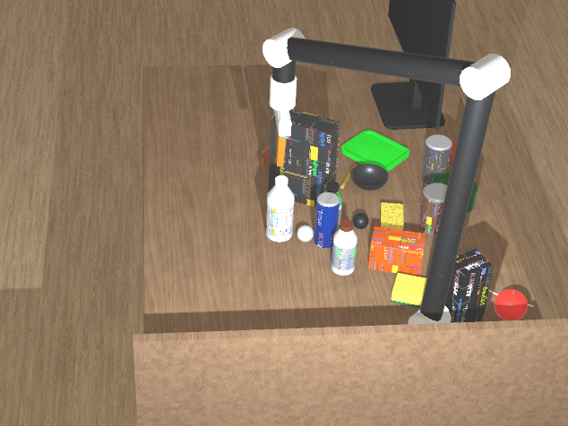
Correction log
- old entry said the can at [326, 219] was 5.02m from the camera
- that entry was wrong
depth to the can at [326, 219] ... 2.86m
